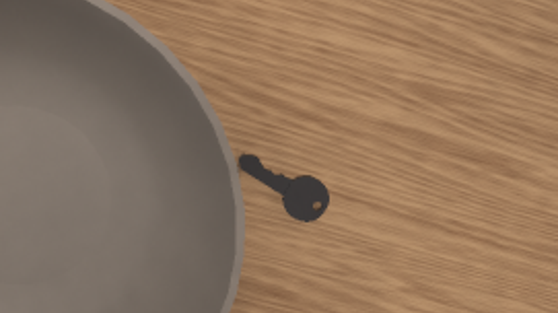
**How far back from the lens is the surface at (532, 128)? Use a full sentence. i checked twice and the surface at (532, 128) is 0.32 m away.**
In camera coordinates, the surface at (532, 128) has a depth of 0.32 m.

